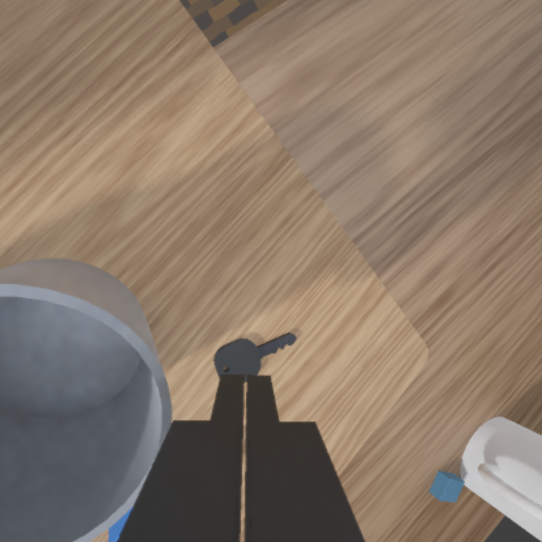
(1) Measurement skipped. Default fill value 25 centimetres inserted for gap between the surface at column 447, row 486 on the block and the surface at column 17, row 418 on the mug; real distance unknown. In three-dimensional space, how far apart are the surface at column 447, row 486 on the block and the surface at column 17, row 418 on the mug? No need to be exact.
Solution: Looks like 34 centimetres.
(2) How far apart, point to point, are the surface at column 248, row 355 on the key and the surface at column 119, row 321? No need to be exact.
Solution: Roughly 12 centimetres in a straight line.
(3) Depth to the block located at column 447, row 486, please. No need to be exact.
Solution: Approximately 28 centimetres.
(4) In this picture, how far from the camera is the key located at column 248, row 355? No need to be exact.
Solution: Its depth is about 19 centimetres.
